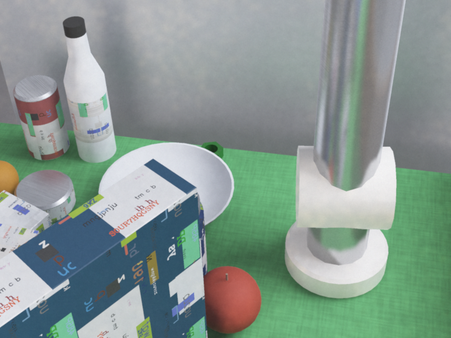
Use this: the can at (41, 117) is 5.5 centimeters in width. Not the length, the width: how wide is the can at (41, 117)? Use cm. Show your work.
Real size ≈ 5.5 cm (given)
Answer: 5.5 cm
